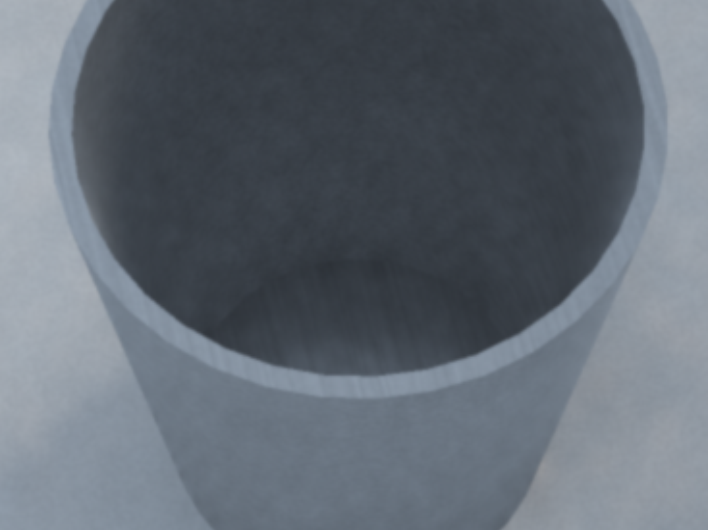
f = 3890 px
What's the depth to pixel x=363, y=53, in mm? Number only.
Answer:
548
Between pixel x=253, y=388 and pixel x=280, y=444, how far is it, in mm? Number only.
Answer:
21
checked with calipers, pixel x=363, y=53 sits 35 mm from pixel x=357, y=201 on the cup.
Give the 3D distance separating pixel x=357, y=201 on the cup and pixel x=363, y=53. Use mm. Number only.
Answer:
35
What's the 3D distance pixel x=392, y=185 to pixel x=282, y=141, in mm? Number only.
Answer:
20
